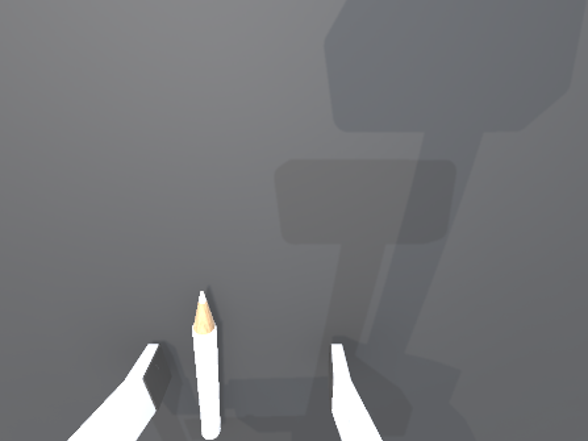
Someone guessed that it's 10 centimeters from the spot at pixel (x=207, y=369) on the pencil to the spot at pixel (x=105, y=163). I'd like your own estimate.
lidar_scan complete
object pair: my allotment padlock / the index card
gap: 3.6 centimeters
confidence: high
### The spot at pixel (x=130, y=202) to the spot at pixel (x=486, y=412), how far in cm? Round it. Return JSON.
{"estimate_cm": 21}

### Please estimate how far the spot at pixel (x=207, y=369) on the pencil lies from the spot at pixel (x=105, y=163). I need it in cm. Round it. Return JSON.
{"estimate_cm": 9}

